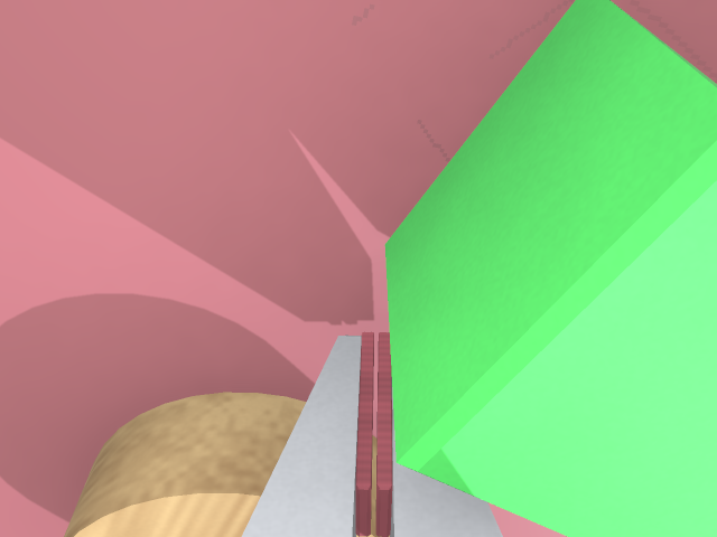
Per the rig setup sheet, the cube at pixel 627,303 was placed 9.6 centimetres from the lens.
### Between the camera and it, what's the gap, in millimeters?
It's 96 millimetres away.

